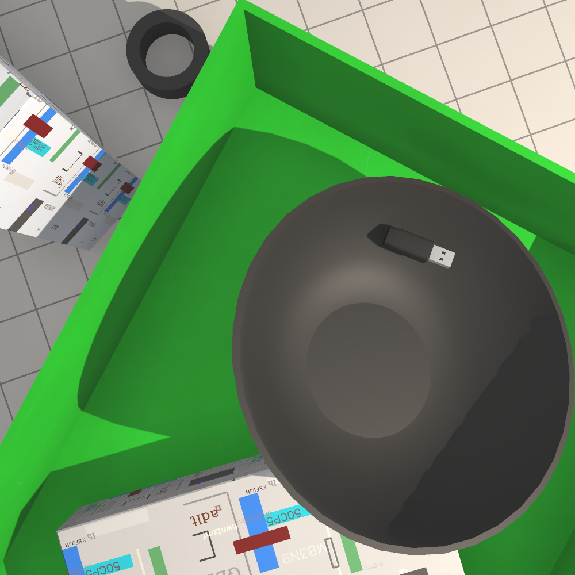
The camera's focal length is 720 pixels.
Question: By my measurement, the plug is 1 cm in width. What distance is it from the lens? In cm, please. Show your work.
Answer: True size = 1.0 cm (from the question)
Edges: (414, 259), (422, 237)
Apparent size = √((422 − 414)² + (259 − 237)²) = 23 px
Depth = focal length × true size ÷ apparent size = 720 × 1.0 ÷ 23 = 31.3 cm
